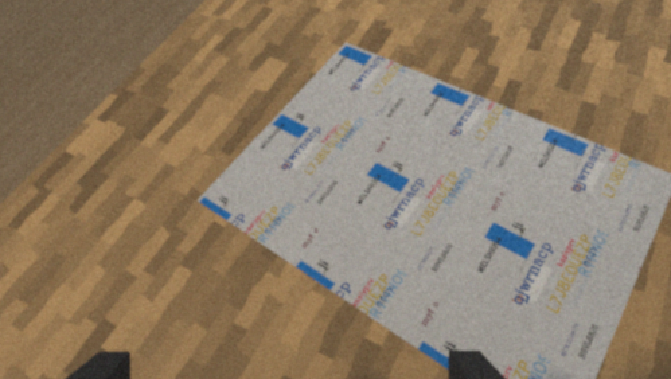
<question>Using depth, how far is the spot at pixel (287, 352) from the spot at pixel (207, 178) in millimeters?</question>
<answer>159</answer>
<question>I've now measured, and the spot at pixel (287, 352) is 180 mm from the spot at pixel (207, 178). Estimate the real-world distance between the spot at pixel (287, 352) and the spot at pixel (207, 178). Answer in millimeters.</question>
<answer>180</answer>
